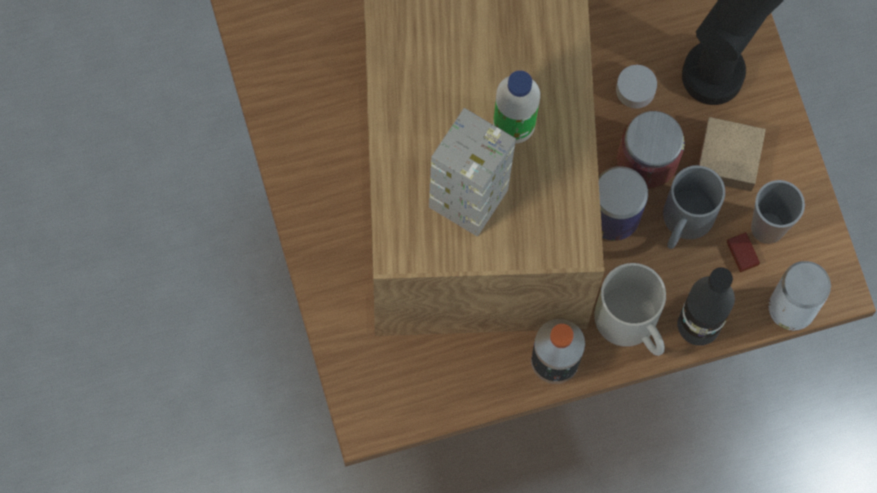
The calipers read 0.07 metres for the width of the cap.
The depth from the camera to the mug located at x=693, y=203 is 4.22 metres.
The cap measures 0.07 metres across.
